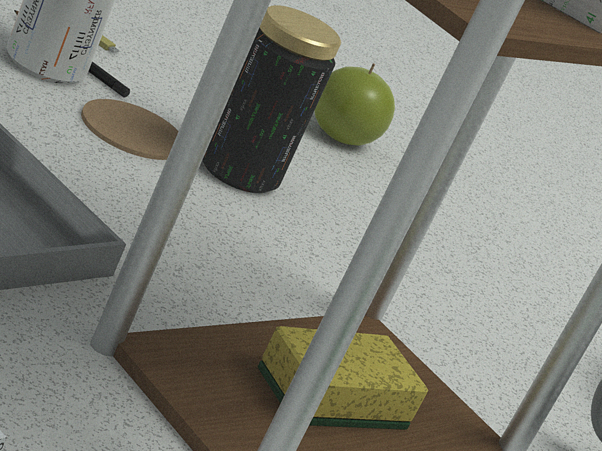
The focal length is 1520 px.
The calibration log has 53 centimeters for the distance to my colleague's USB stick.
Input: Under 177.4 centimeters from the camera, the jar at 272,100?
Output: yes
